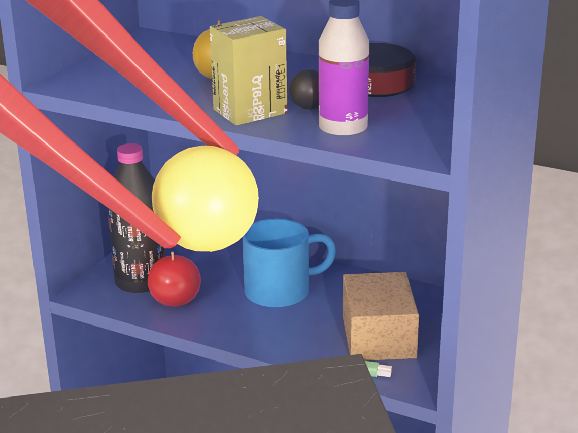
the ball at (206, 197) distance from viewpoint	45.1 centimeters
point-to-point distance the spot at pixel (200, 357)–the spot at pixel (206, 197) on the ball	128.4 centimeters
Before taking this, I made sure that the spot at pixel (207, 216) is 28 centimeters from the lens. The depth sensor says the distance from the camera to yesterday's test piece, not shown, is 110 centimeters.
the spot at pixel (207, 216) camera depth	28 centimeters
